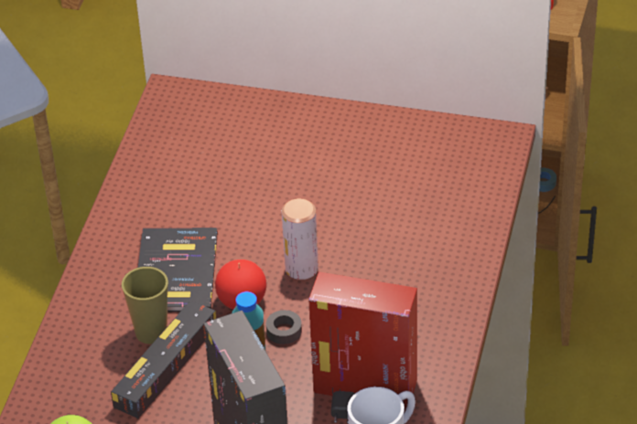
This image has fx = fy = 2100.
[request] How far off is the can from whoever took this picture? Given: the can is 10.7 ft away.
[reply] 10.7 ft
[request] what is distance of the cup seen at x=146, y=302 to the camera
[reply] roughly 10.4 ft
